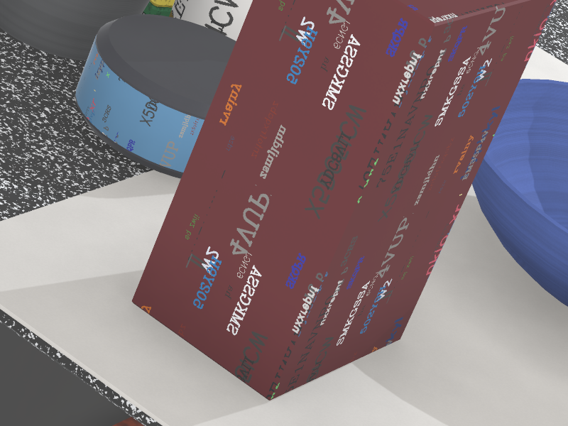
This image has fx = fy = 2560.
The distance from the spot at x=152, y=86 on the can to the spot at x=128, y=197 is 47 mm.
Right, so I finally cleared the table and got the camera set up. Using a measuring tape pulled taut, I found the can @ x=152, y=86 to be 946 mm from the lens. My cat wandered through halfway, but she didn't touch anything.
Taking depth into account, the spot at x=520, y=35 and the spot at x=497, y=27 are 23 mm apart.
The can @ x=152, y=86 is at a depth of 946 mm.
